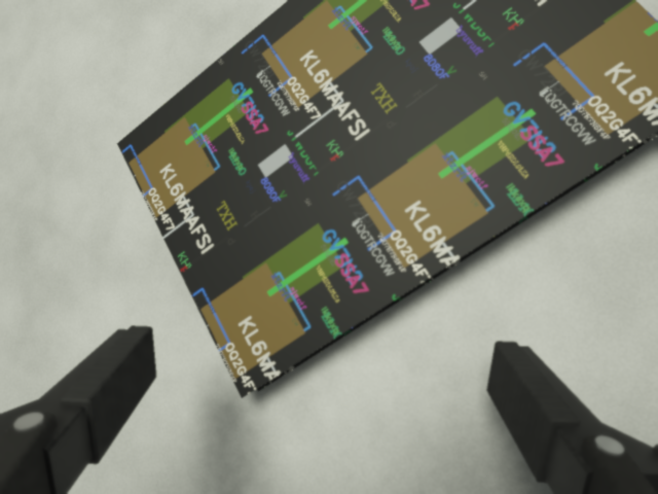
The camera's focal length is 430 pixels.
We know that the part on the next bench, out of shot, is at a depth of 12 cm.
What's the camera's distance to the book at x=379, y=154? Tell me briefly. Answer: 14.9 cm.
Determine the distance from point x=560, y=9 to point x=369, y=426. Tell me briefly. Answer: About 15.1 cm apart.
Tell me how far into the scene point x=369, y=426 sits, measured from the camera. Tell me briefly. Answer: 15.1 cm.
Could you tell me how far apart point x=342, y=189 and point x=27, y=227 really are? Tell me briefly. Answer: ~16.6 cm
